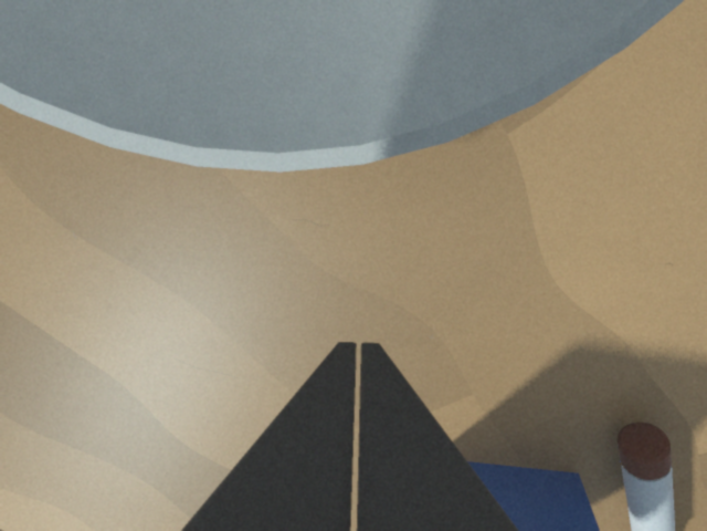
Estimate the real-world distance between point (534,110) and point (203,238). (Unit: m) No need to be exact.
0.07 m
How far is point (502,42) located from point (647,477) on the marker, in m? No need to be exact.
roughly 0.13 m
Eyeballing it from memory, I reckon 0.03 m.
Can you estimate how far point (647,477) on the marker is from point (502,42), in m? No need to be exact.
About 0.13 m apart.
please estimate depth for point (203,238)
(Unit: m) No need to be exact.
The depth is 0.11 m.
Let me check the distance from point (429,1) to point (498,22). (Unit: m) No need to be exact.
0.01 m
